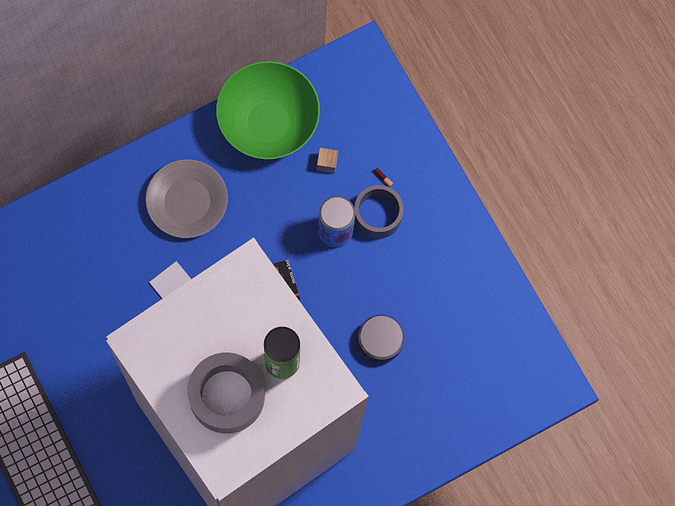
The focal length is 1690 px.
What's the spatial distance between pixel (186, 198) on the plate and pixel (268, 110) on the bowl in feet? Around 0.8 ft.
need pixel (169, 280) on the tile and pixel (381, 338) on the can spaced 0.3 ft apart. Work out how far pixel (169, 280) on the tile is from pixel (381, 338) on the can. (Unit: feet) My estimate is 1.3 ft.
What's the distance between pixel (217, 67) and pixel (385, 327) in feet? ~2.8 ft
